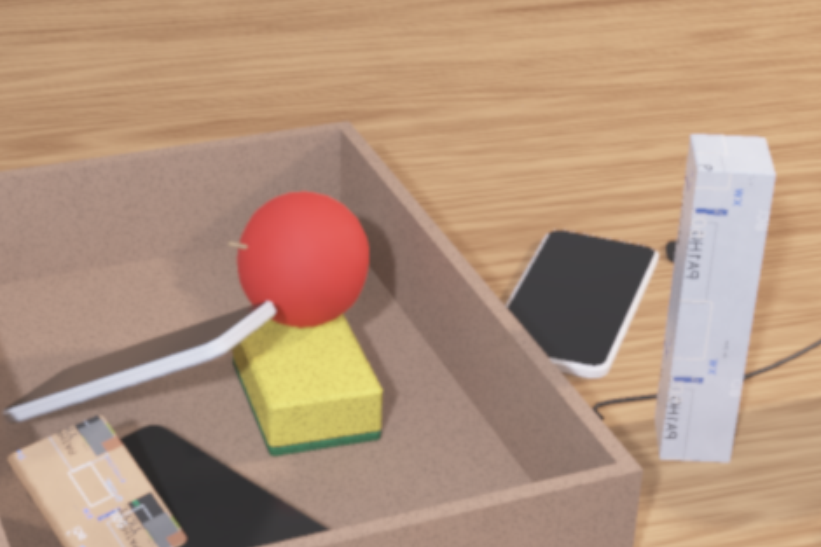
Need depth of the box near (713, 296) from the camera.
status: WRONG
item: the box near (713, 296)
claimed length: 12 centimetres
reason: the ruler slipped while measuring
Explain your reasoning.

Real size ≈ 18.4 cm
Edges: (693, 461), (735, 136)
Size in the image = √((735 - 693)² + (461 - 136)²) = 328 px
Focal length ≈ 1780 px
Depth = focal length × real size / size in the image = 1780 × 18.4 / 328 = 99.9 cm
